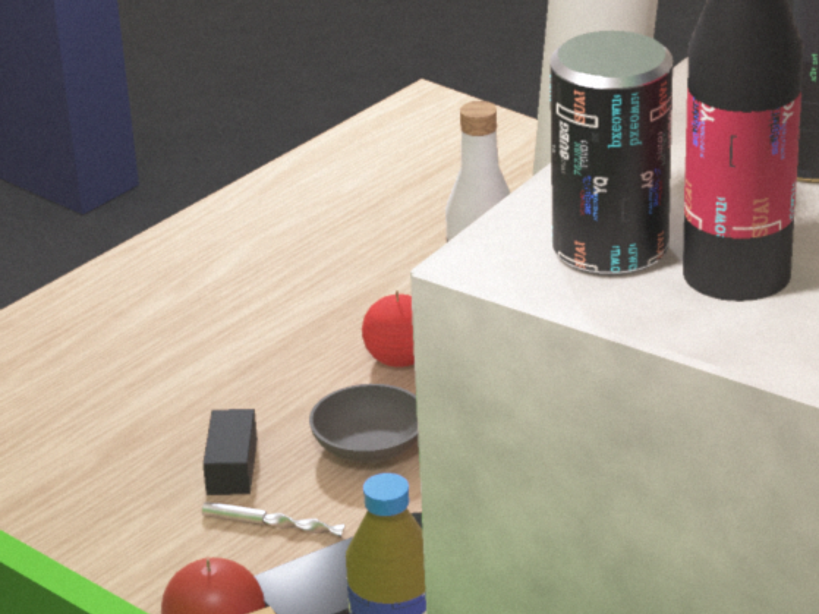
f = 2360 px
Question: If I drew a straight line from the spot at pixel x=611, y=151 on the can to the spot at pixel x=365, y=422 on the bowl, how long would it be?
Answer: 72 cm.

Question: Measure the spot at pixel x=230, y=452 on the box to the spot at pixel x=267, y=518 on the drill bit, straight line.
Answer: 7 cm.

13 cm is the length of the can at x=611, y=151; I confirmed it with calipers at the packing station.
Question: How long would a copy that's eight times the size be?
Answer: 104 cm.

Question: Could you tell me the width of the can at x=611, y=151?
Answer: 6 cm.

